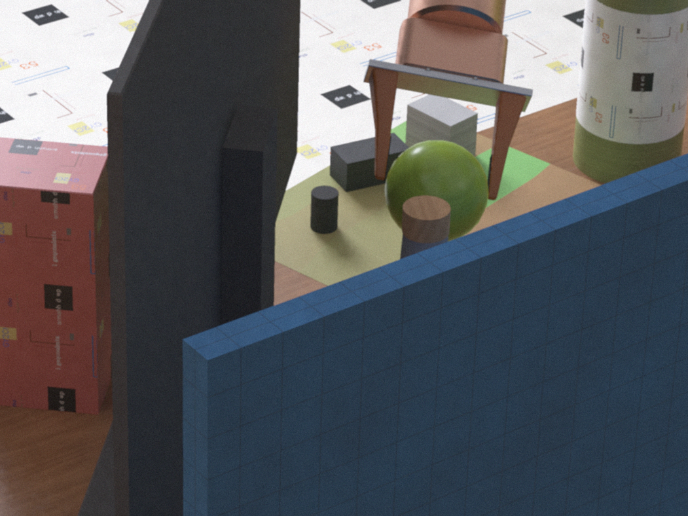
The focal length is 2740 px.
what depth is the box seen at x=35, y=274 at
1.86 metres
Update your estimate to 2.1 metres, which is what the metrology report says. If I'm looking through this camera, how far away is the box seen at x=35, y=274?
2.1 metres
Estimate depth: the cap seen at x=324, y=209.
2.39 metres
